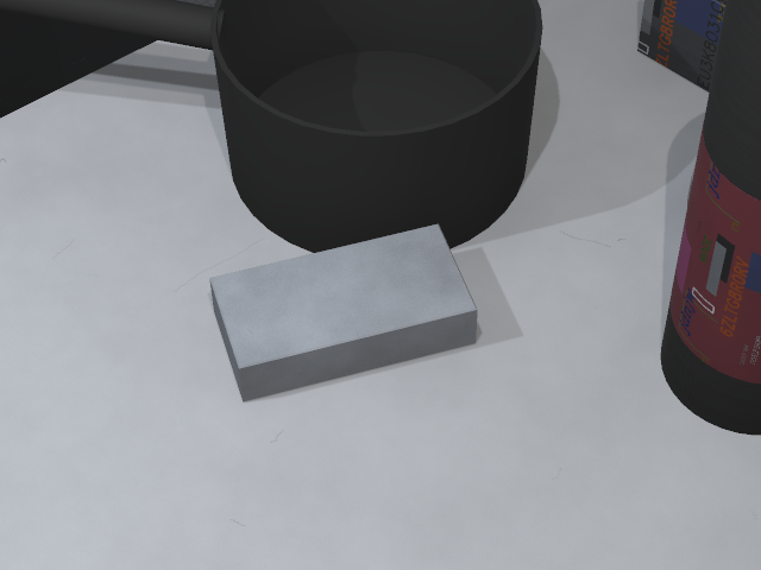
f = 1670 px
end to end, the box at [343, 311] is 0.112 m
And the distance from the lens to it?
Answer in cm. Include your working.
Actual span = 11.2 cm (your figure)
Edge pixels: (223, 340), (463, 280)
Span in pixels = sqrt((463 - 223)^2 + (340 - 280)^2) = 247 px
Distance = focal length * actual span / span in pixels = 1670 * 11.2 / 247 = 75.7 cm
